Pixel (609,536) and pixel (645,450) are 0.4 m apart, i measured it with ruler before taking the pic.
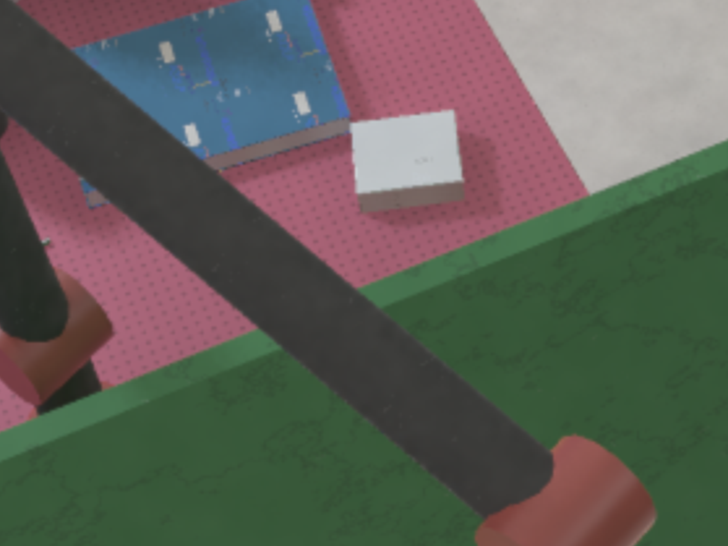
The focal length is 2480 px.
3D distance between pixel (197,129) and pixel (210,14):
0.1 m
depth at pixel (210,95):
1.7 m
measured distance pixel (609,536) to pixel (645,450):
0.4 m
